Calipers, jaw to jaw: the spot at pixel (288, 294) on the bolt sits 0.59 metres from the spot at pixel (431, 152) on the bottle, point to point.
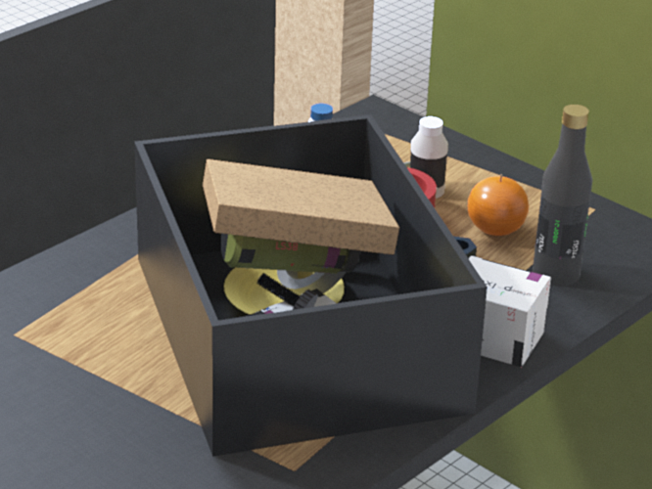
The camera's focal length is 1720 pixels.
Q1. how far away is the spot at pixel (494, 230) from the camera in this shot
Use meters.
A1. Approximately 2.96 metres.

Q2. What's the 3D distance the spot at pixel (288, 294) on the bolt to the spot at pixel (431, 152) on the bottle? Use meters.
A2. 0.59 metres.

